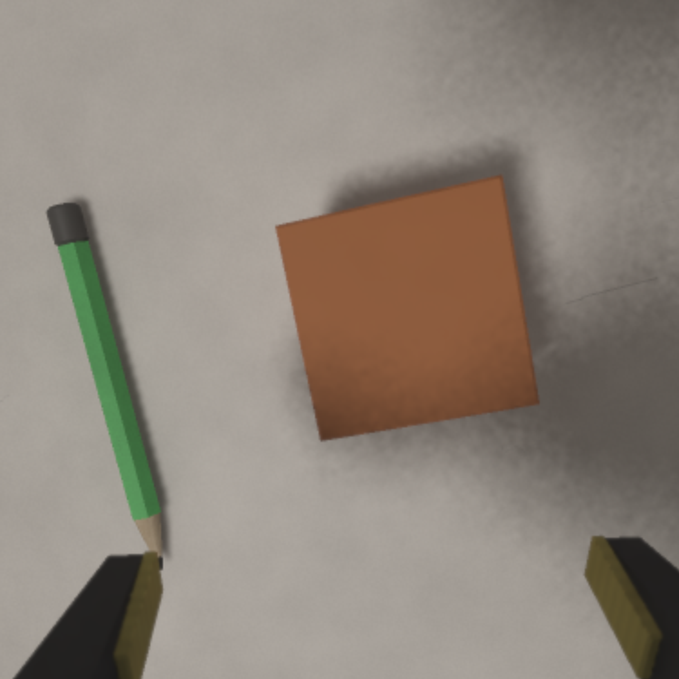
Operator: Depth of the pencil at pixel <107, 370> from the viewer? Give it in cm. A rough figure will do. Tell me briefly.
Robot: It's 20 cm away.
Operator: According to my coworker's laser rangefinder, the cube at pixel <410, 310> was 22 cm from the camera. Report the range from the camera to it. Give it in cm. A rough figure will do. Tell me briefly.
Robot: That's 22 cm.
